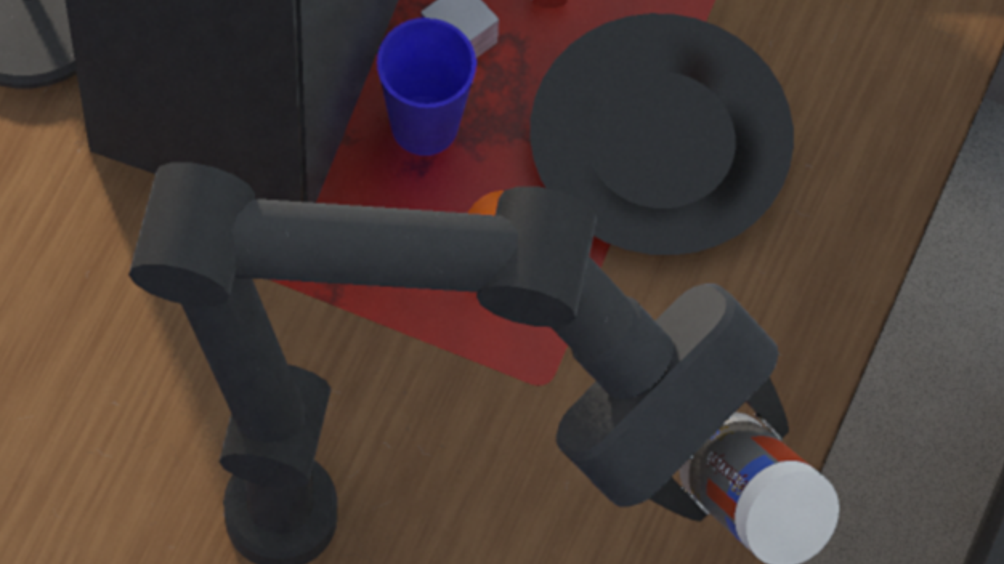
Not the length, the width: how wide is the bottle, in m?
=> 0.06m.
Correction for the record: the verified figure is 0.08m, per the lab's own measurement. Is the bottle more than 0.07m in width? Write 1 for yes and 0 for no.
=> 1
